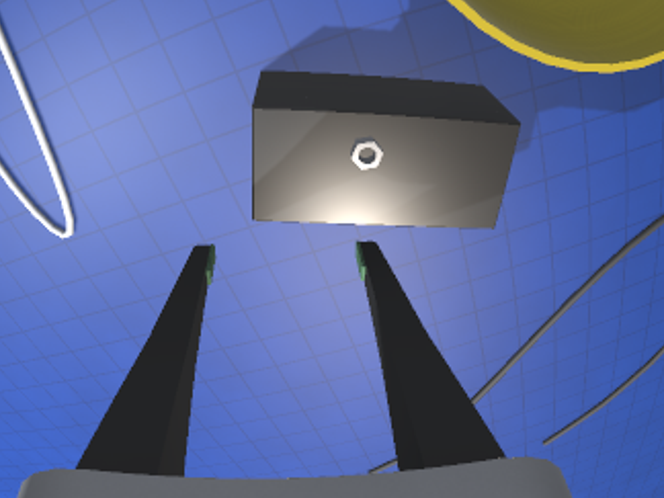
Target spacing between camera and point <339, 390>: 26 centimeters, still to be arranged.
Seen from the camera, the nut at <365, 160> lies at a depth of 17.5 centimeters.
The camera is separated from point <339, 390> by 32.1 centimeters.
